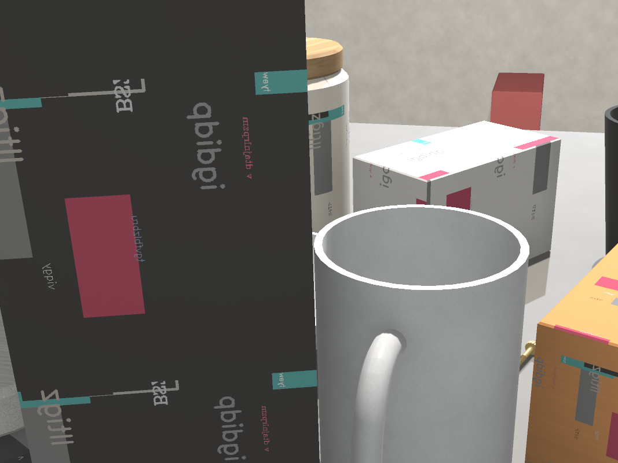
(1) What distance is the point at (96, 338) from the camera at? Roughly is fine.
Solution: Along the camera's viewing axis, the point at (96, 338) is 14 centimetres out.
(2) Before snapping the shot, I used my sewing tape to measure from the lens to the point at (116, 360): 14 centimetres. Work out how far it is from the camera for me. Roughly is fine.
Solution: Measured from the camera, the point at (116, 360) is 14 centimetres away.
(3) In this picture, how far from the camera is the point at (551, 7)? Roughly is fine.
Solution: In camera coordinates, the point at (551, 7) has a depth of 272 centimetres.
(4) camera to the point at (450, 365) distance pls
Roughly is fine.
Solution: The point at (450, 365) sits 26 centimetres from the camera.
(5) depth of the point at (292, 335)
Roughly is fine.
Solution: Measured from the camera, the point at (292, 335) is 14 centimetres away.
